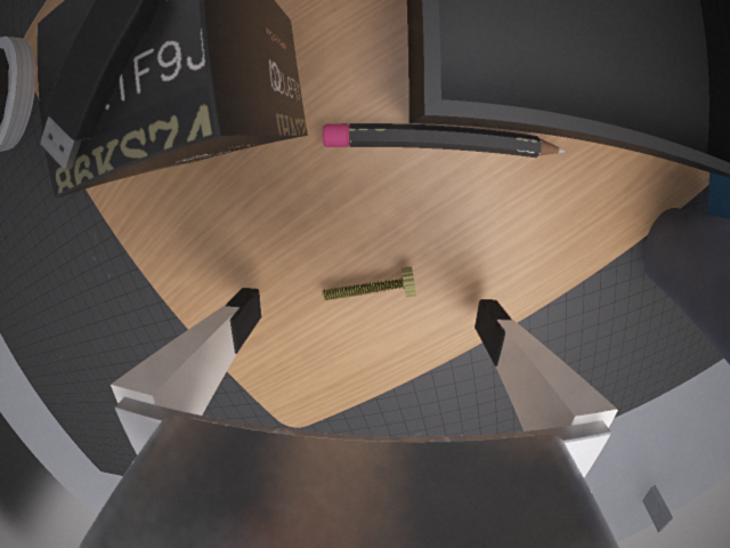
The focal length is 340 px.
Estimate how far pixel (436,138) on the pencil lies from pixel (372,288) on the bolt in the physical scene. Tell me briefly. Close to 7.5 cm.
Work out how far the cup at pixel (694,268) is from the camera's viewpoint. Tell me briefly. Estimated at 10.9 cm.
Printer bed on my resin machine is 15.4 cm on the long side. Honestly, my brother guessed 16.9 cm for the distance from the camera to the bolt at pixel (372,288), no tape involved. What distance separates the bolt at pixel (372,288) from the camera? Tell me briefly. Estimated at 16.2 cm.
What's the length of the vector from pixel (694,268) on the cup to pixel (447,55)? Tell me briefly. Straight line: 15.7 cm.
